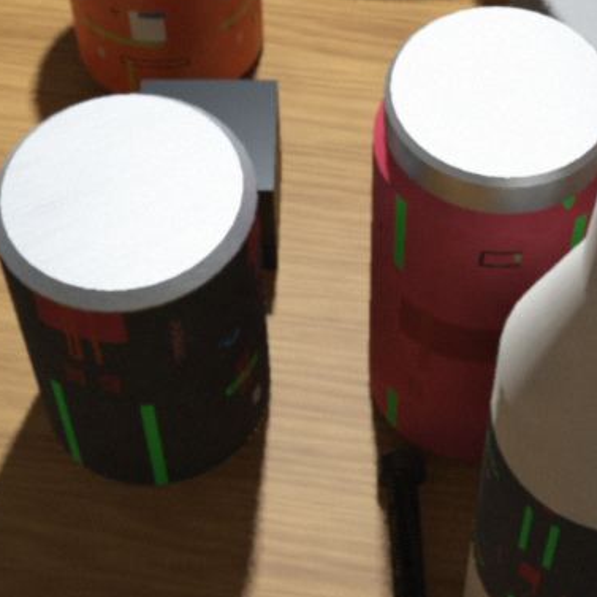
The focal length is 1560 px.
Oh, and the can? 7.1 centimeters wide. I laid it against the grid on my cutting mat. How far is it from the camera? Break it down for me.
Real size ≈ 7.1 cm, as given
Edges: (11, 300), (264, 281)
Apparent size = √((264 − 11)² + (300 − 281)²) = 254 px
Distance from the camera = focal length × real size ÷ apparent size = 1560 × 7.1 ÷ 254 = 43.6 cm
